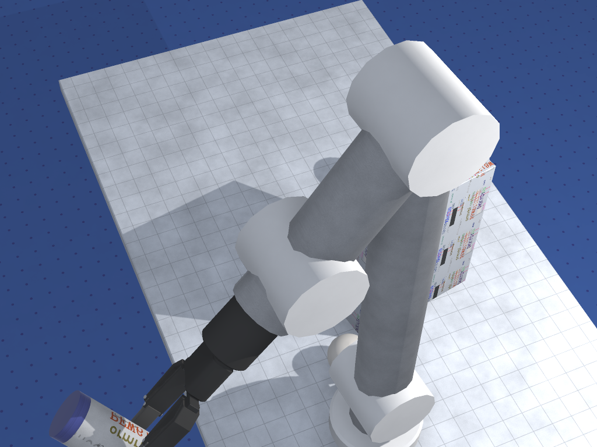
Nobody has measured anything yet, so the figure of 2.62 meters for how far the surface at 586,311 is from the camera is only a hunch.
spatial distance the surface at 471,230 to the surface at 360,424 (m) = 0.35
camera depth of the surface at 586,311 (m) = 2.55
